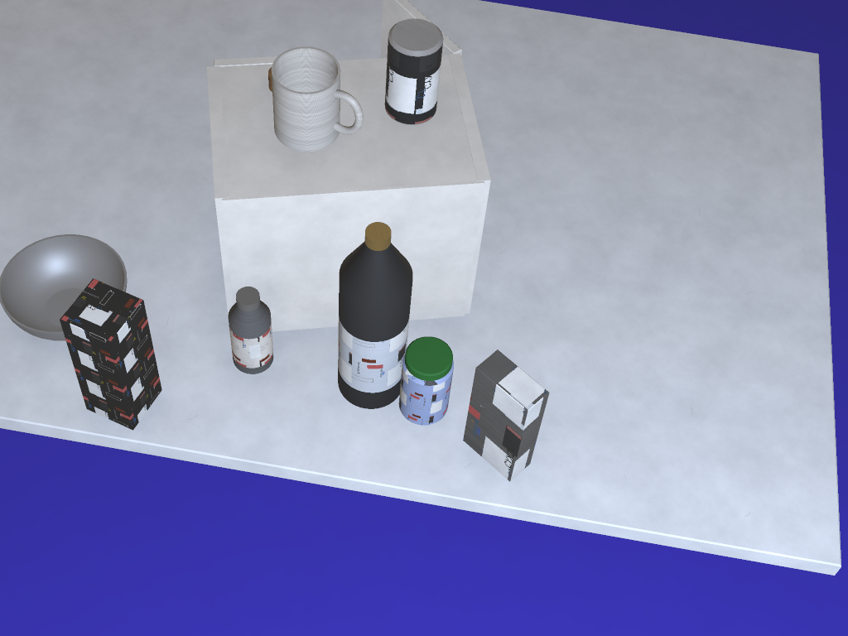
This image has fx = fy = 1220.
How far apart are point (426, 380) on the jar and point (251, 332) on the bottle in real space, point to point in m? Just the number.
0.23
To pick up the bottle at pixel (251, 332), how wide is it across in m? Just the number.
0.05
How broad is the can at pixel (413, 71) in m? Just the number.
0.06
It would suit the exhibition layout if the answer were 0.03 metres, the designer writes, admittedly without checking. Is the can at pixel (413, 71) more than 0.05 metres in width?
yes
